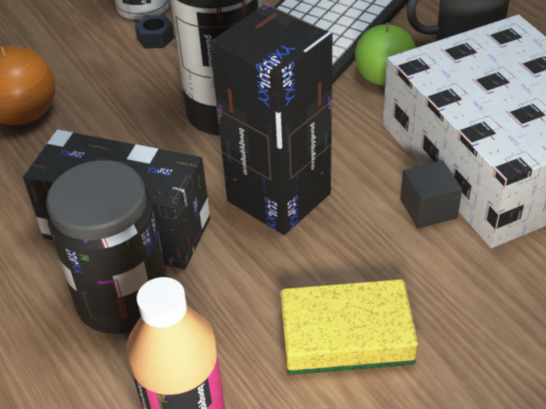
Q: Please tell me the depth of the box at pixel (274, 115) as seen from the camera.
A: That's 71.2 centimeters.
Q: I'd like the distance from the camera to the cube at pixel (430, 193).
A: Approximately 78.7 centimeters.
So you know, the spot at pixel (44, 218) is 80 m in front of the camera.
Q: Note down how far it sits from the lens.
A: Roughly 80 centimeters. The 80 m figure must have the wrong number or unit.
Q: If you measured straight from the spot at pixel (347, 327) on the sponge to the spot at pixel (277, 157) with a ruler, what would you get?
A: My estimate is 15.6 centimeters.
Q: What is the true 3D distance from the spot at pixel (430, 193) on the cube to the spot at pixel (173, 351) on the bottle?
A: The distance is about 32 centimeters.
